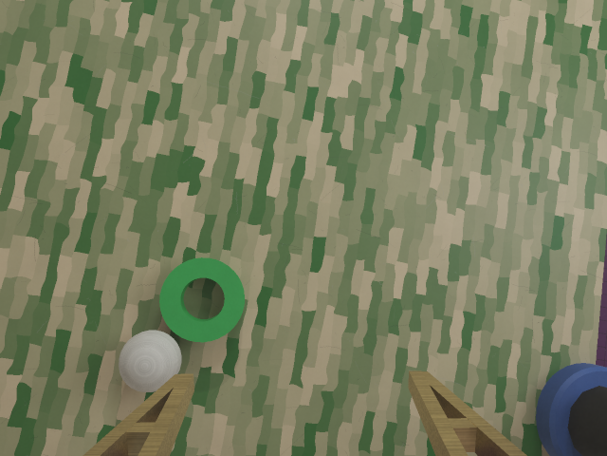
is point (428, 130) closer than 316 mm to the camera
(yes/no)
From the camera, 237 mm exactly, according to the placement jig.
Yes
